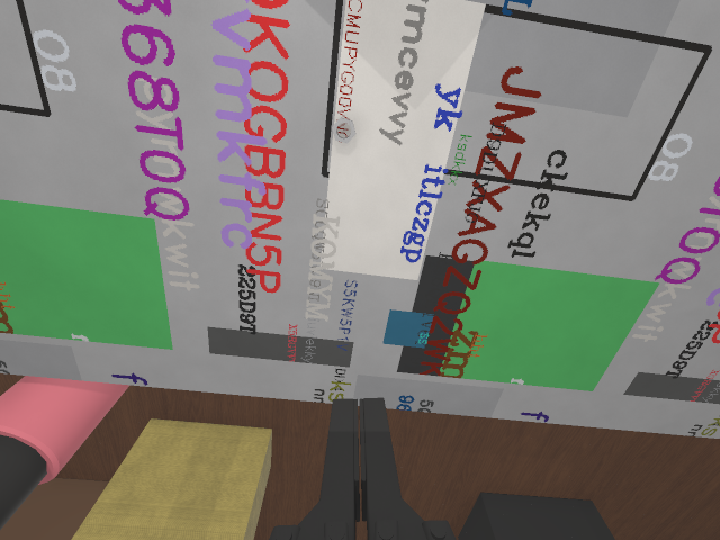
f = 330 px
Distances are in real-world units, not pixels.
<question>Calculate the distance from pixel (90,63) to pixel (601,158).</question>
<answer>Approx. 31 centimetres</answer>
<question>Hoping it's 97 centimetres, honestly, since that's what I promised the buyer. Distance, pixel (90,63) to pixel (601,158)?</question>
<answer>Approx. 31 centimetres</answer>
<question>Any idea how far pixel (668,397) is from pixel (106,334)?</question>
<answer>Approx. 50 centimetres</answer>
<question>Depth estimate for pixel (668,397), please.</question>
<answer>Approx. 31 centimetres</answer>
